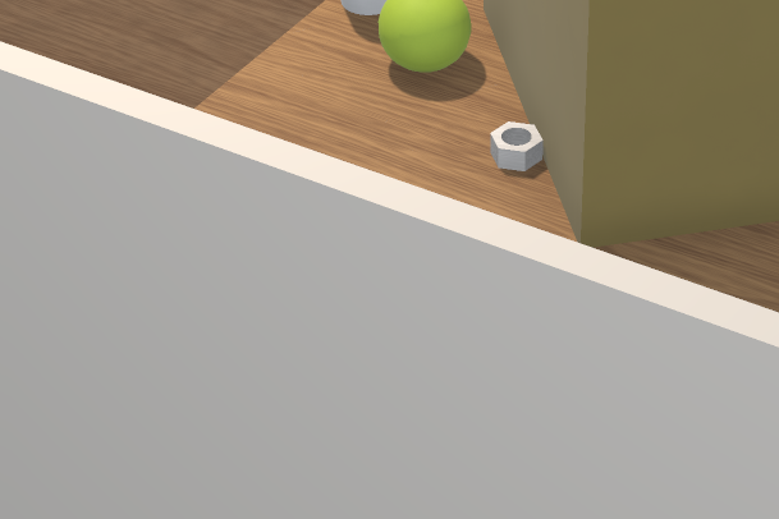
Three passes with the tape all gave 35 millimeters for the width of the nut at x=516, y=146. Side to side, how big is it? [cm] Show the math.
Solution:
Real span ~ 3.5 cm (from the question)
Answer: 3.5 cm
